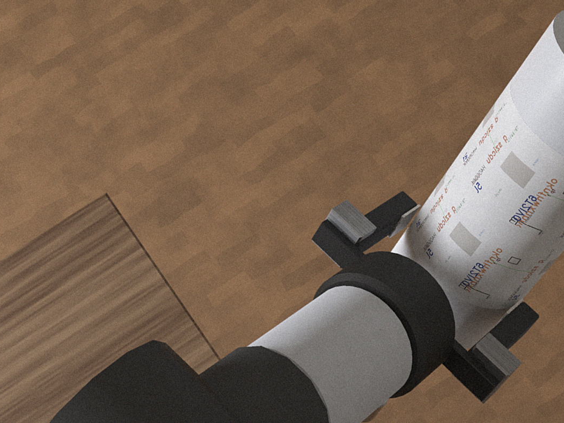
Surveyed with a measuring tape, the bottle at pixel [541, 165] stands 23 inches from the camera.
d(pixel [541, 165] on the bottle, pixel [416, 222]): 4 inches
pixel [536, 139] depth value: 22.8 inches
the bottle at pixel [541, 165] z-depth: 23 inches
